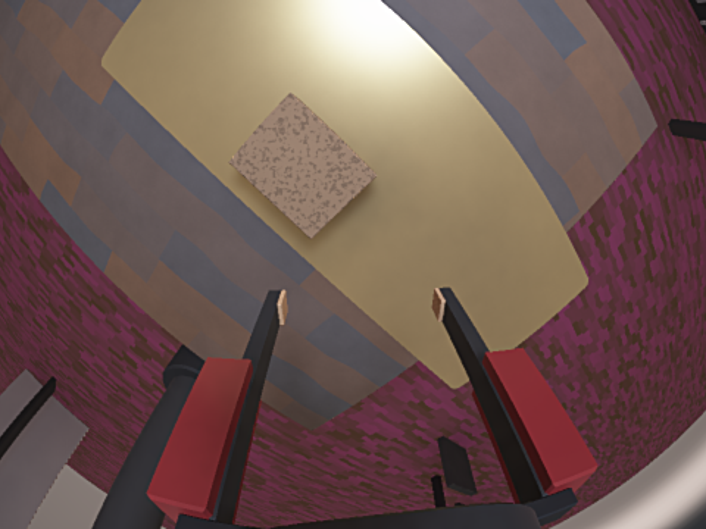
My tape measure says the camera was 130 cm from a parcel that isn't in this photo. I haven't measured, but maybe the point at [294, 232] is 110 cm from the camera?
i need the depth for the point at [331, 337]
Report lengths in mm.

326

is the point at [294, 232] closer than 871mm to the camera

yes

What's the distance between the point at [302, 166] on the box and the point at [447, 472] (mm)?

1438

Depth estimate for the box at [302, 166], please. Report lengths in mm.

231

